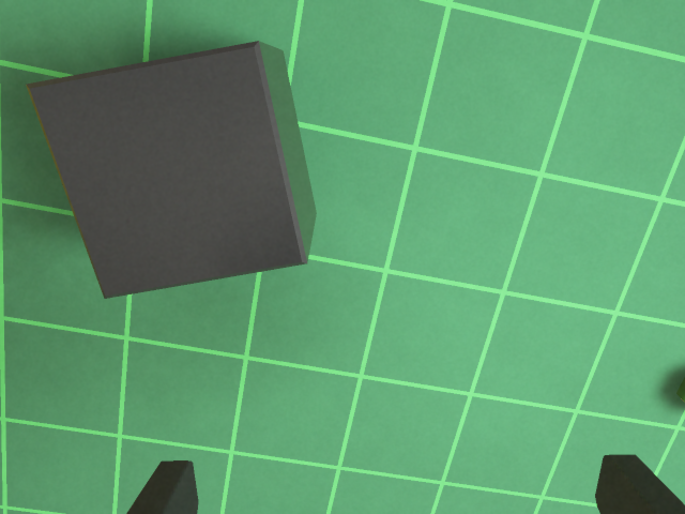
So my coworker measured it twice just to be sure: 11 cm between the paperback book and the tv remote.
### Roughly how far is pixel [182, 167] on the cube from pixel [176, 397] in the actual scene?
approx. 10.9 cm

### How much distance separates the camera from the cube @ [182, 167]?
approx. 11.6 cm

